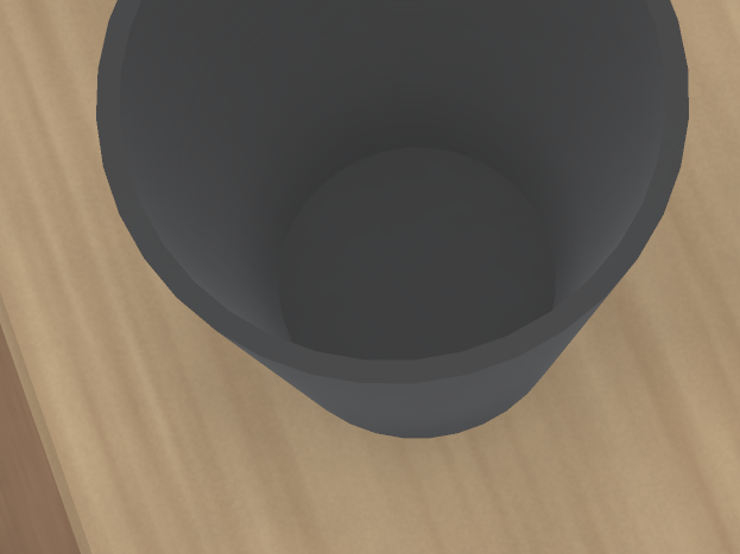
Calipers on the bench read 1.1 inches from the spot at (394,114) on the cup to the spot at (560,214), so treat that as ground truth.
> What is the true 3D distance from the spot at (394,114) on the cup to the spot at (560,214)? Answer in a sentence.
I'll go with the given 1.1 inches.
